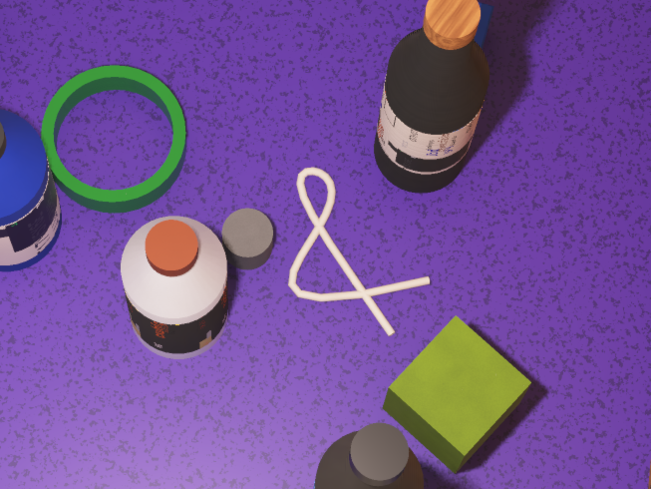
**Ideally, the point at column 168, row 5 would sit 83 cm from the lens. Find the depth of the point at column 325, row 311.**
Approximately 137 cm.

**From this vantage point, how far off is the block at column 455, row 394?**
Approximately 130 cm.

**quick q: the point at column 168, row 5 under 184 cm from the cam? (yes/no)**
Yes.

